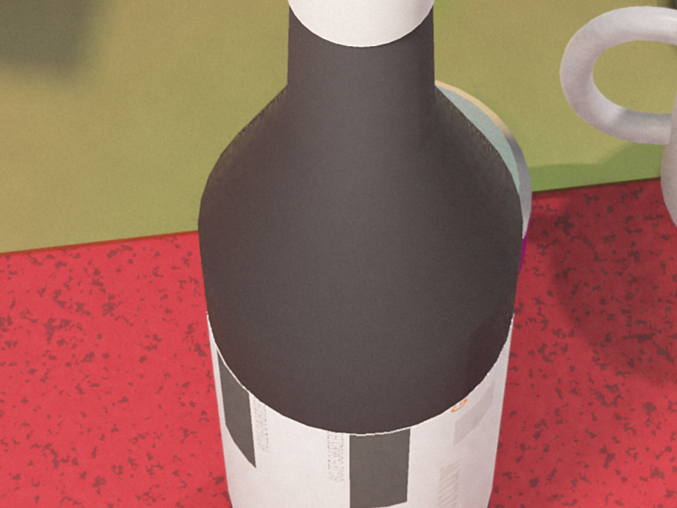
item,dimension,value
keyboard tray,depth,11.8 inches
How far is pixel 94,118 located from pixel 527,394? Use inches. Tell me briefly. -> Close to 6.7 inches.
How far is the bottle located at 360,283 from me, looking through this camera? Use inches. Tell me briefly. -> It's about 20.8 inches away.
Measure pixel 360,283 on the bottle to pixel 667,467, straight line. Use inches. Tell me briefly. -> I get 9.2 inches.
